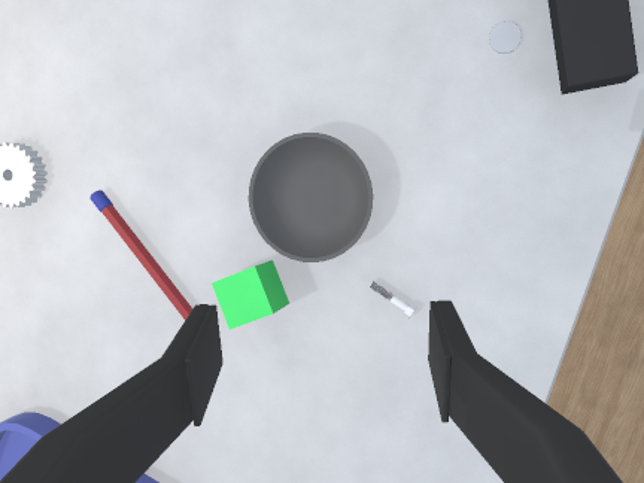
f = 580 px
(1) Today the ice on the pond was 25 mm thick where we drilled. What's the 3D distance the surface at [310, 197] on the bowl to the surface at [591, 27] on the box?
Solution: 204 mm.
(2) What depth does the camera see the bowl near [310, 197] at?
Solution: 409 mm.
